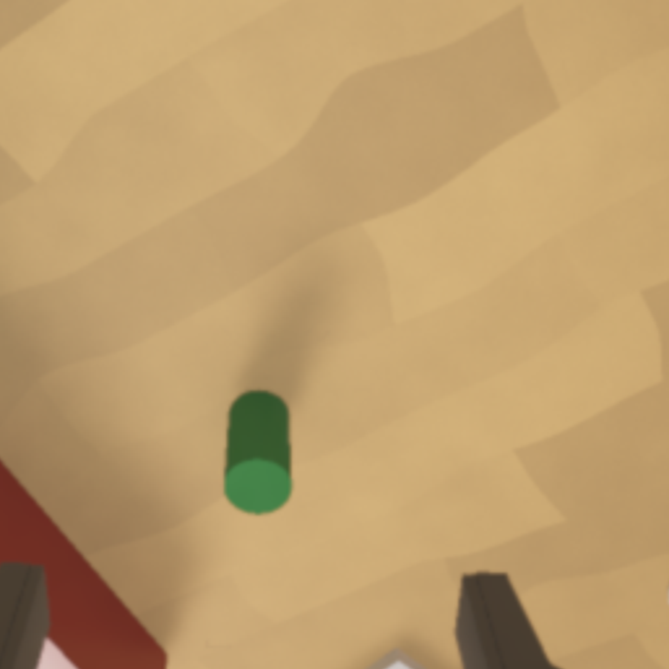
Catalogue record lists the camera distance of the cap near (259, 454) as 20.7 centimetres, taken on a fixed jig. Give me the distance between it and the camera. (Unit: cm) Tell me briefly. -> I'll go with the given 20.7 centimetres.
